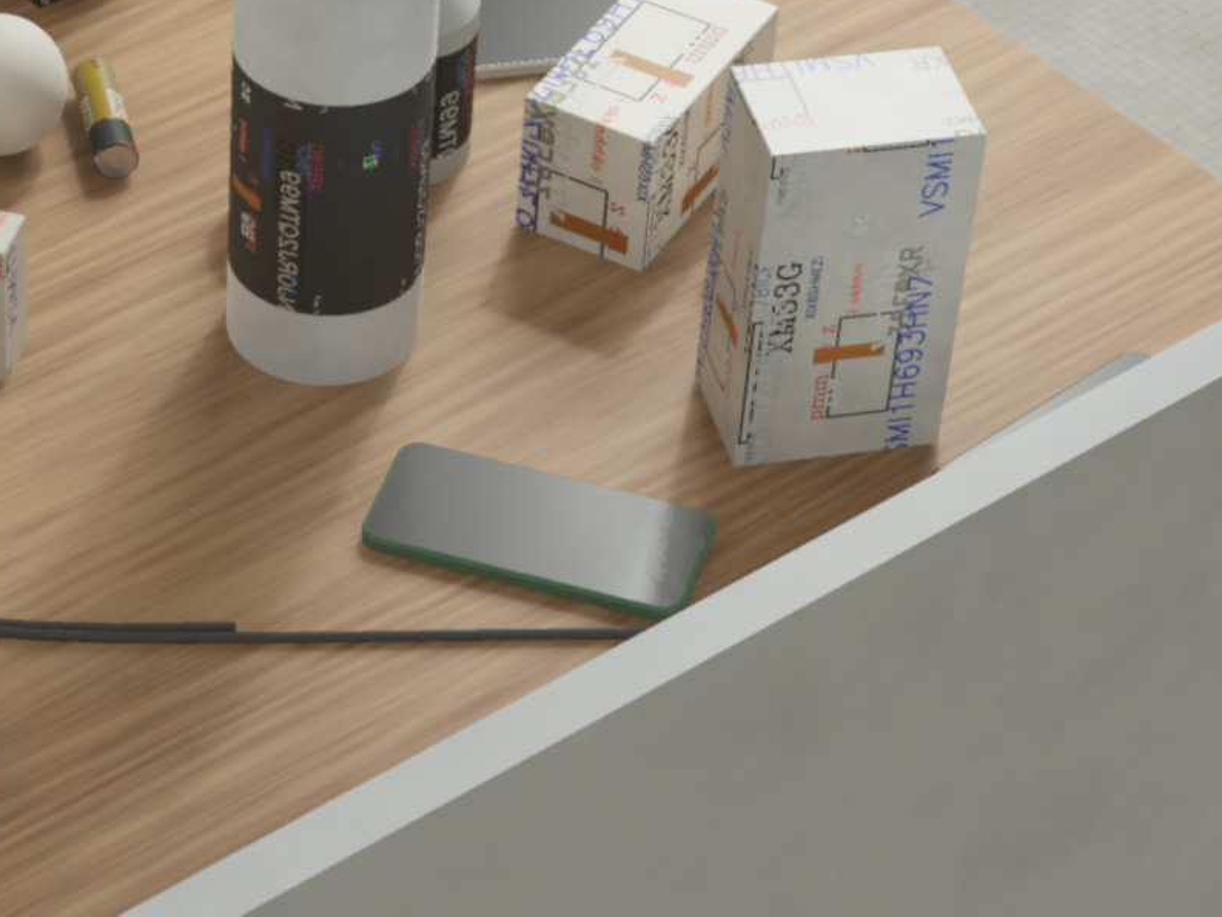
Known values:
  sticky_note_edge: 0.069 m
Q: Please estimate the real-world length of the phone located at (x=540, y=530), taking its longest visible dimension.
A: close to 0.14 m
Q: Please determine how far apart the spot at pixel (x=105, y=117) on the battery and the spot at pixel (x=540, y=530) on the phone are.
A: Close to 0.33 m.
